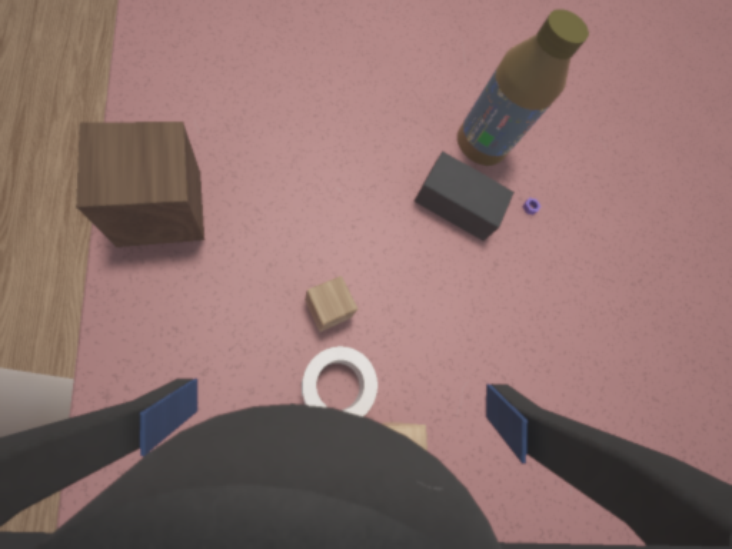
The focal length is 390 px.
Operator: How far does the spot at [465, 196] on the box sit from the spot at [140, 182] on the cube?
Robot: 228mm.
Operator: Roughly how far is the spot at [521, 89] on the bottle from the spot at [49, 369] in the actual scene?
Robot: 1281mm.
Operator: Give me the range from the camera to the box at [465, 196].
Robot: 311mm.
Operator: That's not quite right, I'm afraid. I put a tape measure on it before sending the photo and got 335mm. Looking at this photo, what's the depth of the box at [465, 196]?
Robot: 335mm.
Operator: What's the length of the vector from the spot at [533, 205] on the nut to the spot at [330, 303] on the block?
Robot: 234mm.
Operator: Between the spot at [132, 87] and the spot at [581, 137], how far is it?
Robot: 453mm.
